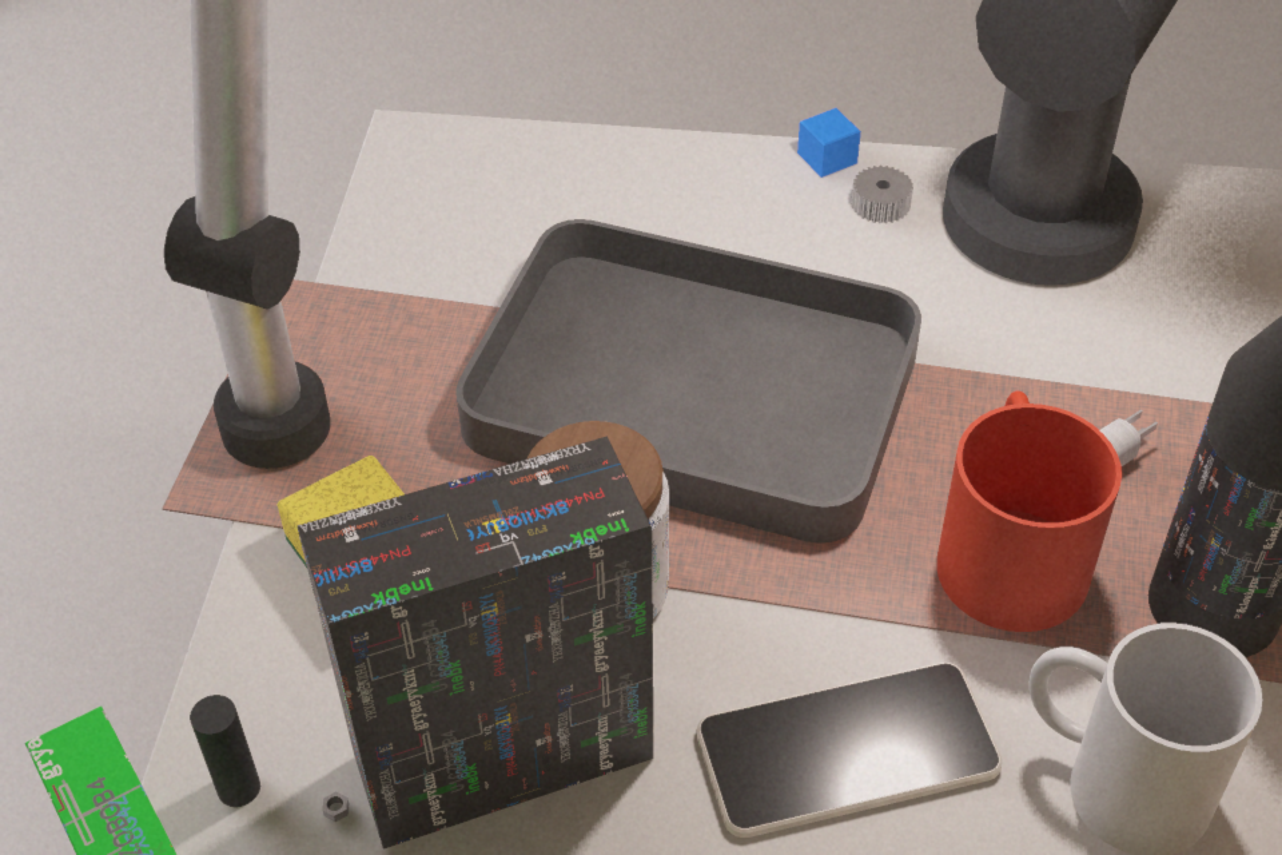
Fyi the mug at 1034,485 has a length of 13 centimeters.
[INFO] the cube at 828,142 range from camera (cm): 125.3
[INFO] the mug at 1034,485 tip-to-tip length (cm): 13
